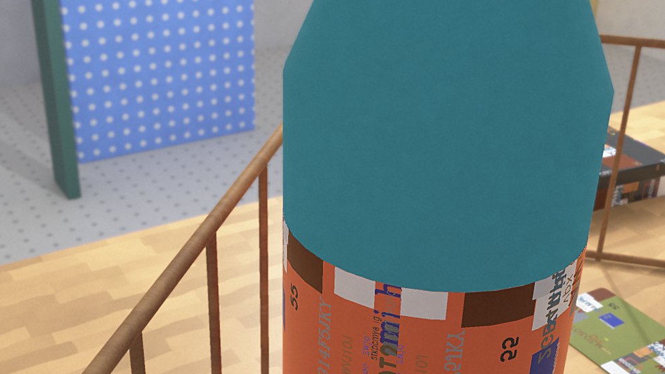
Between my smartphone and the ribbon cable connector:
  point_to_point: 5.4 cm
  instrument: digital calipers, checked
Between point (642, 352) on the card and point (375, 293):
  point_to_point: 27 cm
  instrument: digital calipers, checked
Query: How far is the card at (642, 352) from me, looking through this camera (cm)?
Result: 39.8 cm.
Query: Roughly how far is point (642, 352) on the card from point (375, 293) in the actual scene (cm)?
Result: 27 cm.
